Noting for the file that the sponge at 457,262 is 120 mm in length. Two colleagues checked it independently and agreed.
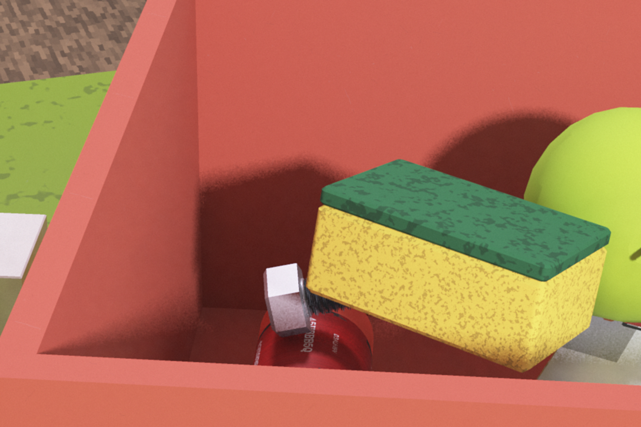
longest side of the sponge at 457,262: 120 mm
